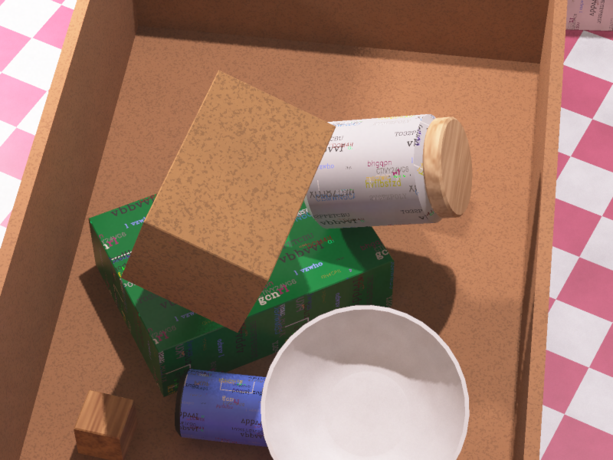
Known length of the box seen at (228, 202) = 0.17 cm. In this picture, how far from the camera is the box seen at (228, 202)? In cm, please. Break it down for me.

0.17 cm can't be right, so I'll go by the picture.
Physical span ≈ 16.9 cm
Edge pixels: (180, 305), (277, 98)
Apparent span = sqrt((277 - 180)^2 + (305 - 98)^2) = 229 px
Focal length ≈ 1770 px
Depth = focal length * physical span / apparent span = 1770 * 16.9 / 229 = 130.6 cm
